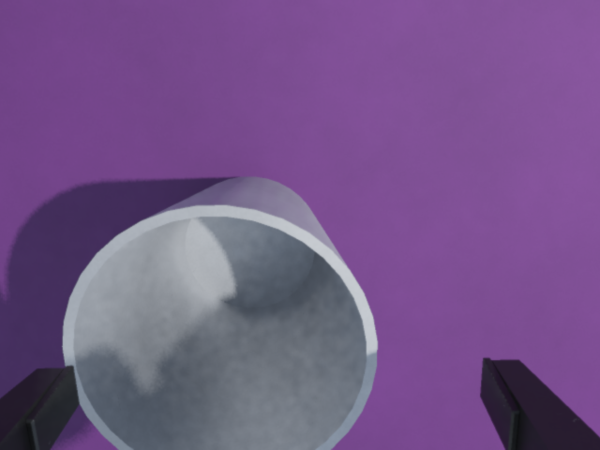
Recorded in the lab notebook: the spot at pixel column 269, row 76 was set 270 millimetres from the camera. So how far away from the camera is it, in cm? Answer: 27
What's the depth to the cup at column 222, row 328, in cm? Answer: 27.9
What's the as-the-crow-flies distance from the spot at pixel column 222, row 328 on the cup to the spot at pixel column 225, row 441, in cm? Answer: 6.9
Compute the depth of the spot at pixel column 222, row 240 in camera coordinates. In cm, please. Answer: 28.8
